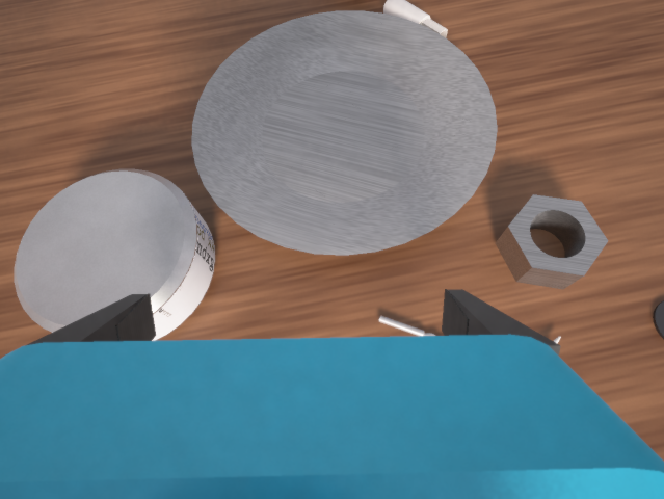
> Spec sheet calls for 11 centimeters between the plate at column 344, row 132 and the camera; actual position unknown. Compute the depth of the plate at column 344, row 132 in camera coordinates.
24 centimeters
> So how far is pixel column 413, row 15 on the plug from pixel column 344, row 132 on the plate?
9.5 centimeters
